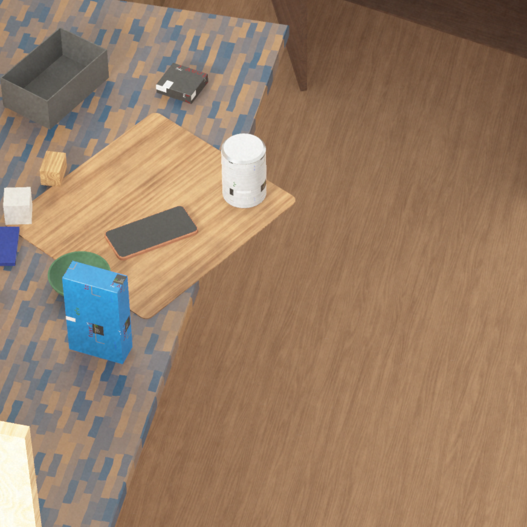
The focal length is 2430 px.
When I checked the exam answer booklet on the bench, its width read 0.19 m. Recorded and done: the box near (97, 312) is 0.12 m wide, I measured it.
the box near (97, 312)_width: 0.12 m
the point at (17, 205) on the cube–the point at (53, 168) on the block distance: 0.13 m
